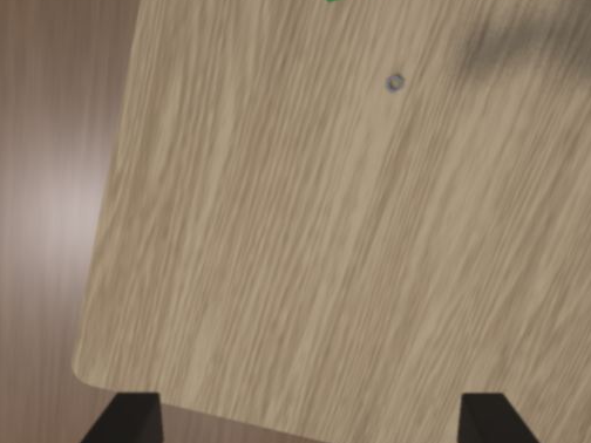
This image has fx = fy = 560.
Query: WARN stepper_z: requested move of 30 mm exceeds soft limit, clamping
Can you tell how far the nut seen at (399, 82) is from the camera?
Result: Around 362 mm.
